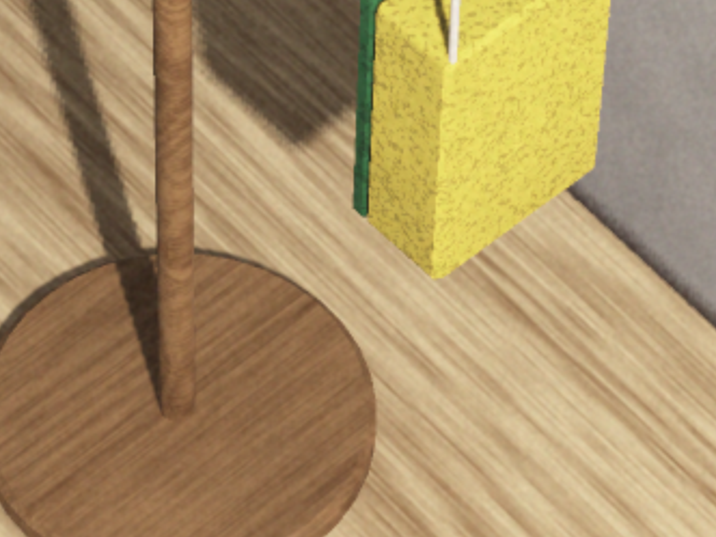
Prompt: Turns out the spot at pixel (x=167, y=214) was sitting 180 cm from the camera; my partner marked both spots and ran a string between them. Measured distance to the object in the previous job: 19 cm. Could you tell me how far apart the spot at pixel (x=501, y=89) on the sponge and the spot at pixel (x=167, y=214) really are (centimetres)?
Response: Around 20 centimeters

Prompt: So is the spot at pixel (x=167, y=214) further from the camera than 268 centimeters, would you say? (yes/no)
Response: No

